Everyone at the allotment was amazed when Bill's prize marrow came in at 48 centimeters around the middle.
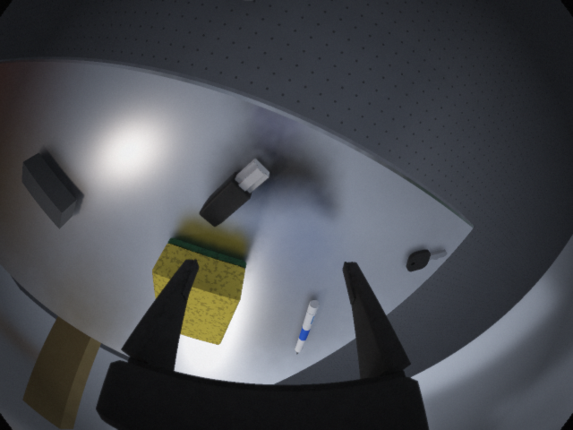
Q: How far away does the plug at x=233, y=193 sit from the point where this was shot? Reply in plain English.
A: It's about 11.4 centimeters away.
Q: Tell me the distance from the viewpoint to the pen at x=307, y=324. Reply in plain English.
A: Around 20.4 centimeters.
